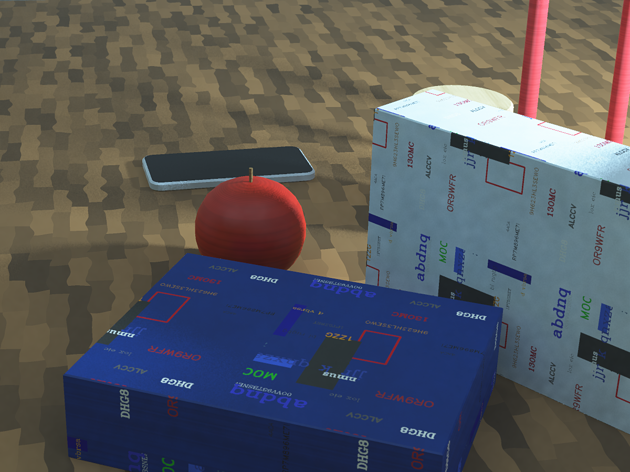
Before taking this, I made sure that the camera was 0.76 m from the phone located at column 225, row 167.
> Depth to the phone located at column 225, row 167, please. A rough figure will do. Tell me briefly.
No need to estimate: it's 0.76 m.
